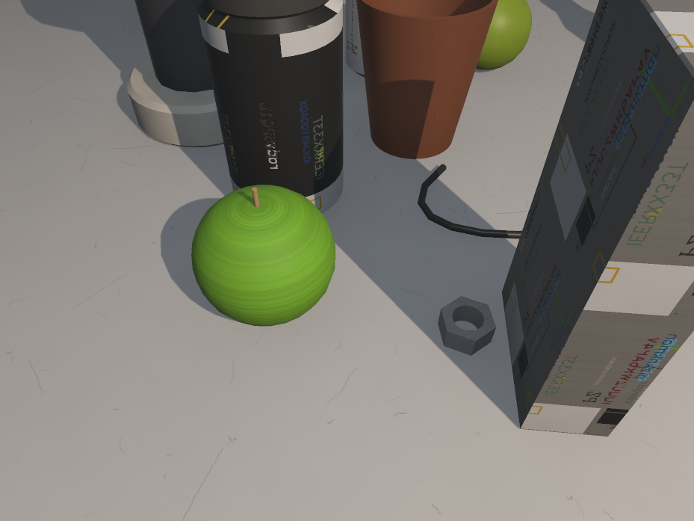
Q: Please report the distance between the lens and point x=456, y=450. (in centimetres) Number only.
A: 24.7
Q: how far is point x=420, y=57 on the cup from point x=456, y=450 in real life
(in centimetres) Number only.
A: 22.8
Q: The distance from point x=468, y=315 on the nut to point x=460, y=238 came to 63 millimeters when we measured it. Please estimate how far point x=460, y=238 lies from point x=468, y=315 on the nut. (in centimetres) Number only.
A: 6.3
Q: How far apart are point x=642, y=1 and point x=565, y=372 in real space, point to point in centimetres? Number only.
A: 12.8
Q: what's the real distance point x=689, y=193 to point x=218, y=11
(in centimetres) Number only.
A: 20.8
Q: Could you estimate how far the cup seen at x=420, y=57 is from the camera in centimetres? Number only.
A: 31.9
